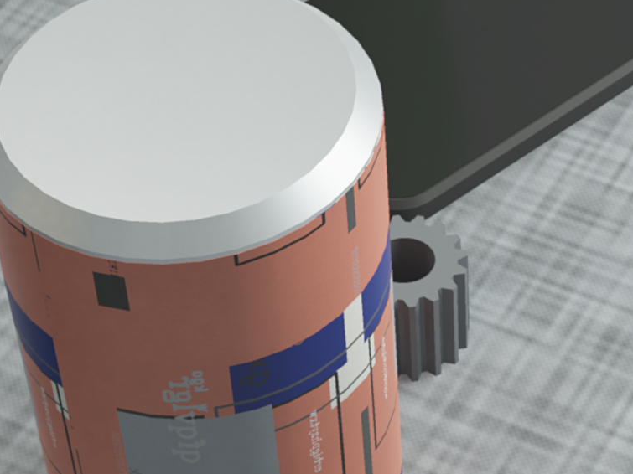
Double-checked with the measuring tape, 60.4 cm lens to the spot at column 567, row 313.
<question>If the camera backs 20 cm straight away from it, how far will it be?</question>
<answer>80.4 cm</answer>
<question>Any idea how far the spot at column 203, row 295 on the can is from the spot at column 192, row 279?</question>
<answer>0.5 cm</answer>
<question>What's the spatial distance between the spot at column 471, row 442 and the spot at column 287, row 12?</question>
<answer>14.9 cm</answer>
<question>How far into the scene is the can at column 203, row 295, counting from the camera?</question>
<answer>43.8 cm</answer>
